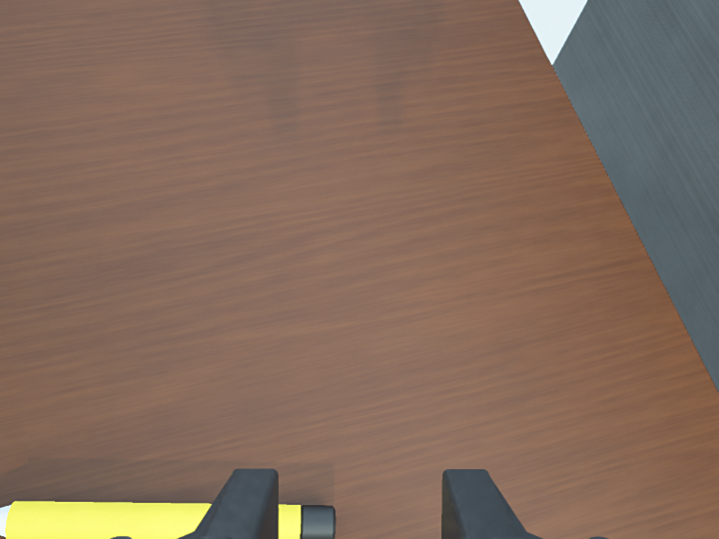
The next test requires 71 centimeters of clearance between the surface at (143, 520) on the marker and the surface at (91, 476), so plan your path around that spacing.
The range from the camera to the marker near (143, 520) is 22.8 centimeters.
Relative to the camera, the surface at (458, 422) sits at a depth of 27 centimeters.
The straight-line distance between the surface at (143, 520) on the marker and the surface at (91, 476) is 3 centimeters.
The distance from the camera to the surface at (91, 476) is 24.4 centimeters.
